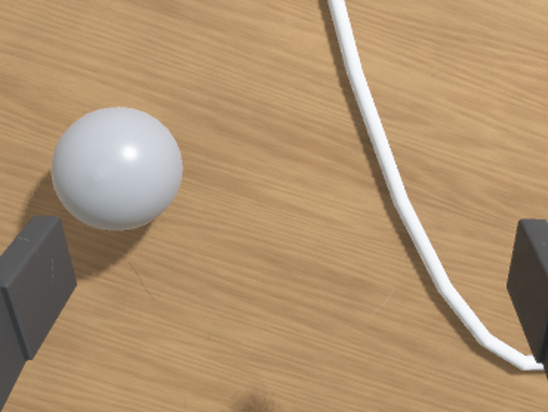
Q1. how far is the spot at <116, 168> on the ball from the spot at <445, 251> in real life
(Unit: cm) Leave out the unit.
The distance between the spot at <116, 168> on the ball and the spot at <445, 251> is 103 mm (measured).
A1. 10.3

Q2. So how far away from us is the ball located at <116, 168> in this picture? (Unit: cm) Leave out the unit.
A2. 15

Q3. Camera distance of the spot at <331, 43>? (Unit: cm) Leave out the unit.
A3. 17.4

